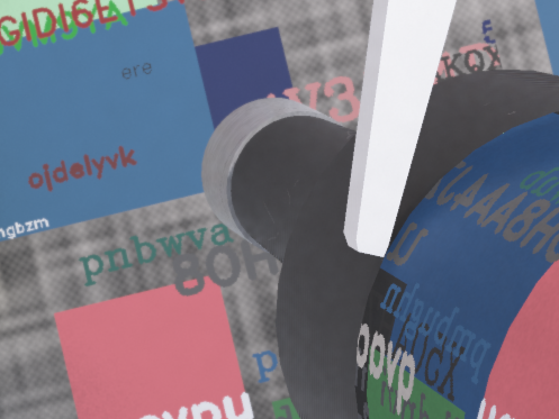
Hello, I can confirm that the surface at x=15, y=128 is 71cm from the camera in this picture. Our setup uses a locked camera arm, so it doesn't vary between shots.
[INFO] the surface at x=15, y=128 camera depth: 71cm
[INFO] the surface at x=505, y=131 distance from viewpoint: 34cm
